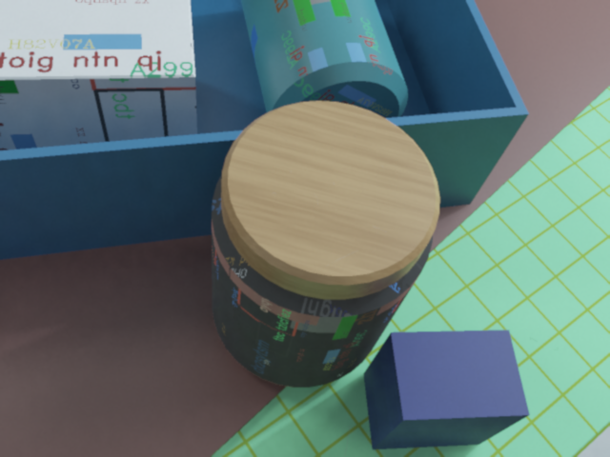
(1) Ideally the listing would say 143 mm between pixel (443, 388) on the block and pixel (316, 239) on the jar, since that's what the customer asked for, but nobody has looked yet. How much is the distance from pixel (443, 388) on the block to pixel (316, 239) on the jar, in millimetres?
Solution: Just about 84 mm.
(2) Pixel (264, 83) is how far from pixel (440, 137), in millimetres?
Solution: About 92 mm.
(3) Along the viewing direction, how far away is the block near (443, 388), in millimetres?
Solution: Close to 238 mm.
